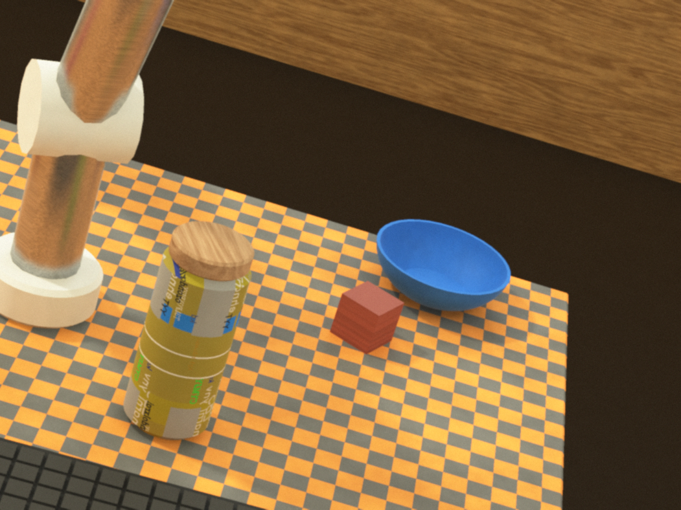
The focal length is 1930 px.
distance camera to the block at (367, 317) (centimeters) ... 156
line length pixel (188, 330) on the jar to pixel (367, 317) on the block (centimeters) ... 25
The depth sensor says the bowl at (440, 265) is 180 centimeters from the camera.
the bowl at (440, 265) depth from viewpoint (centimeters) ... 180
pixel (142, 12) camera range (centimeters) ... 136
